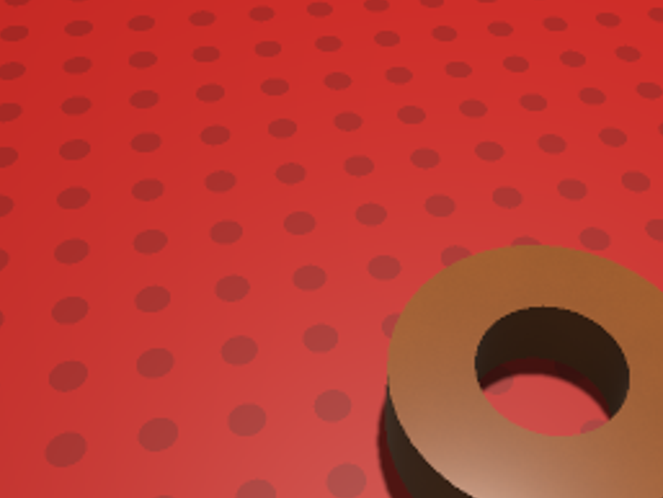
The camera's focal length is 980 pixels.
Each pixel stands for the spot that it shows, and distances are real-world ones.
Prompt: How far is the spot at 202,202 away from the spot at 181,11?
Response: 8.5 centimeters

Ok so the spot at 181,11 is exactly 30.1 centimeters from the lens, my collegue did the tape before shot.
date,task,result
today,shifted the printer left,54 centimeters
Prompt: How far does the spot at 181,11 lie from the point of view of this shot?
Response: 30.1 centimeters

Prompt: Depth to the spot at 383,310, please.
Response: 22.3 centimeters

